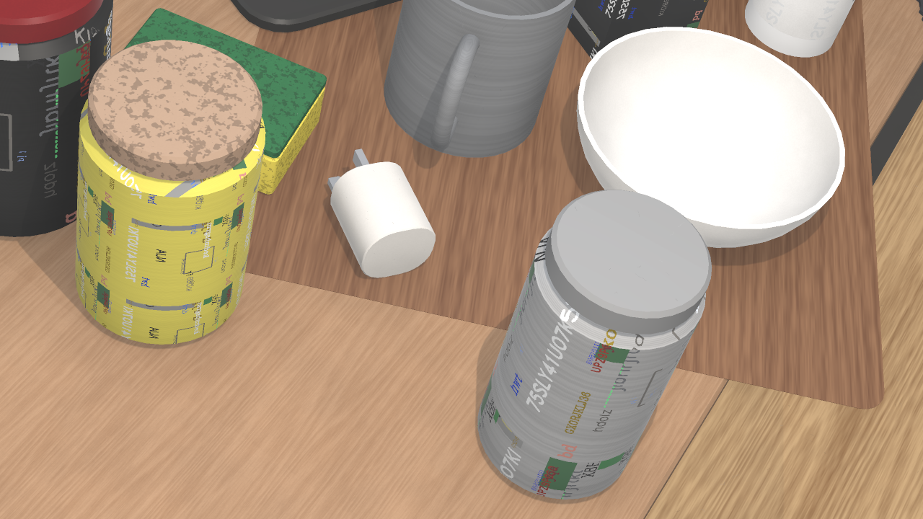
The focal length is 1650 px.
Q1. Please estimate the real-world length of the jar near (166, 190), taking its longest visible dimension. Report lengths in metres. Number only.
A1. 0.148

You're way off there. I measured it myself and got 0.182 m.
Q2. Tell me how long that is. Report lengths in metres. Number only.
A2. 0.182

